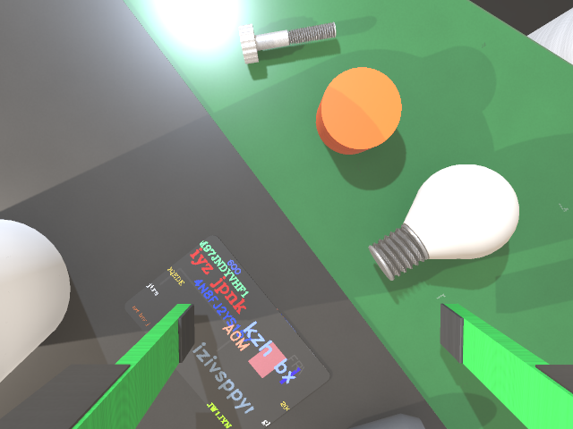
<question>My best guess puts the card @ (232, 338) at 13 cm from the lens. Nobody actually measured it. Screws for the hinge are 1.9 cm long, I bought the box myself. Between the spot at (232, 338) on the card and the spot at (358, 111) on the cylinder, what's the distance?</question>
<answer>My estimate is 11.2 cm.</answer>
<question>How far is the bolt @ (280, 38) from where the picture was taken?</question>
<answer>Approximately 14.4 cm.</answer>
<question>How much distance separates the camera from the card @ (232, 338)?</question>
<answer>I'd say 16.3 cm.</answer>
